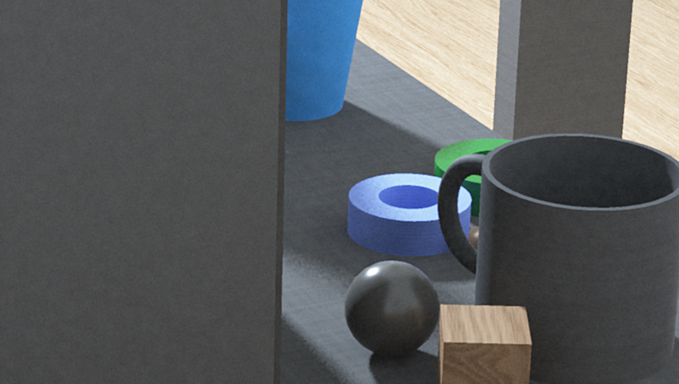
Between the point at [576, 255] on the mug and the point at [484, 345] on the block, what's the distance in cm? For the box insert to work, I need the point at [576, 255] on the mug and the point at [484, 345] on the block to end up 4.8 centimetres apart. 6
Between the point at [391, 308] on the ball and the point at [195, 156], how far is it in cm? 19.3
